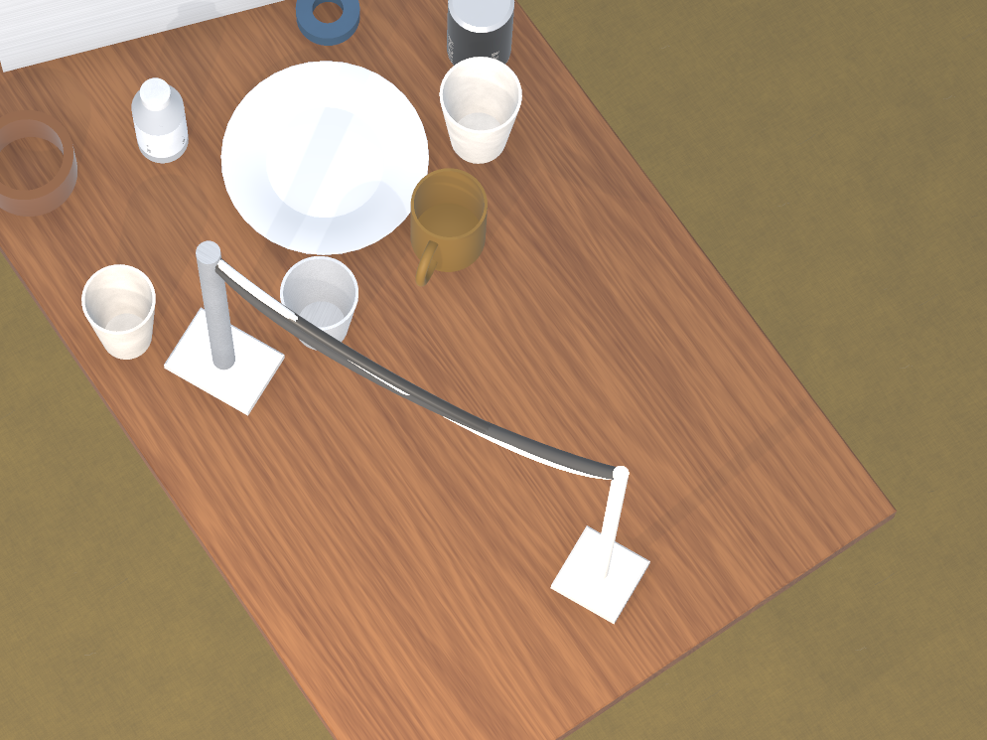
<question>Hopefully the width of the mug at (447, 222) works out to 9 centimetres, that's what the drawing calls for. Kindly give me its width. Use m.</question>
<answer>0.07m.</answer>
